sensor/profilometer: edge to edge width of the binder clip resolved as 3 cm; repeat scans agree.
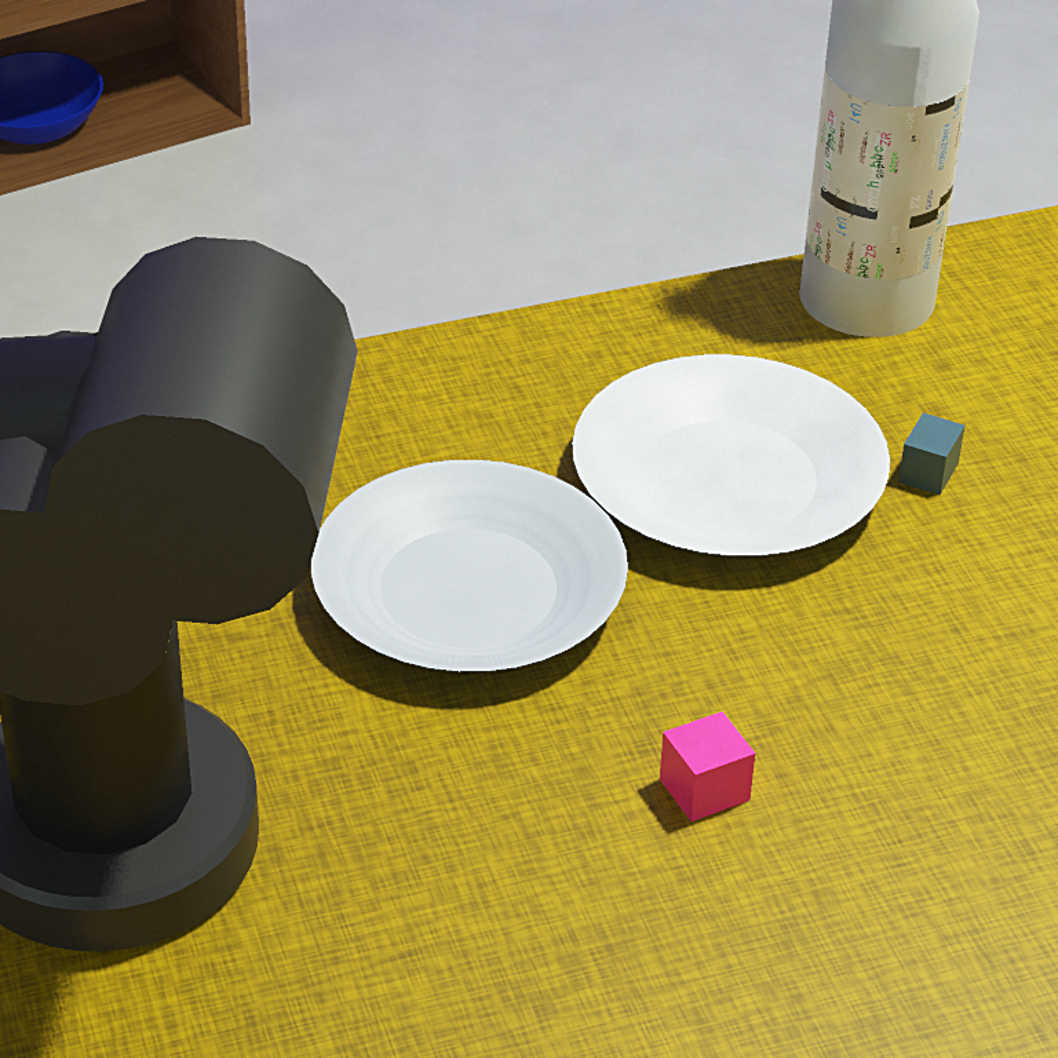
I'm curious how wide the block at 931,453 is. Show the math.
Distance ~ 138.1 cm
Opposite edges: (903, 445), (958, 461)
Size in pixels = sqrt((958 - 903)**2 + (461 - 445)**2) = 57 px
Focal length ~ 2670 px
Actual size = distance * size in pixels / focal length = 138.1 * 57 / 2670 = 2.9 cm
